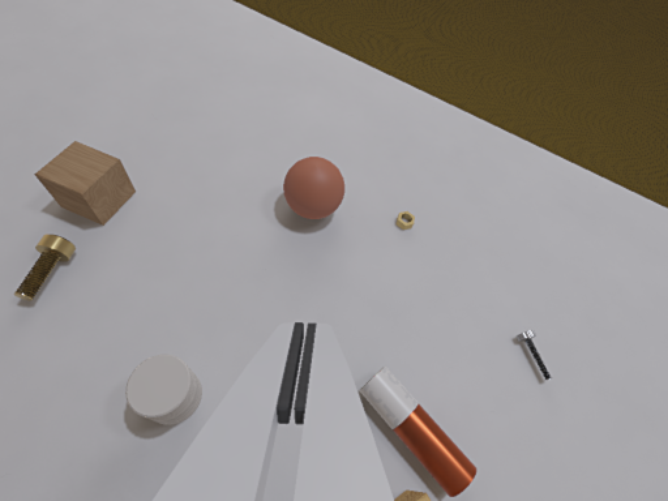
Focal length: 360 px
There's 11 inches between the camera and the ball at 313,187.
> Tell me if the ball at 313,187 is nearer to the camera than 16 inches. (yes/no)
yes
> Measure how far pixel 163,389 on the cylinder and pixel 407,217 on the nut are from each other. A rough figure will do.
I get 9 inches.
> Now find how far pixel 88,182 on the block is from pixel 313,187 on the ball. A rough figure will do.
It comes to 6 inches.
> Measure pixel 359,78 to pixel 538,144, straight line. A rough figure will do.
60 inches
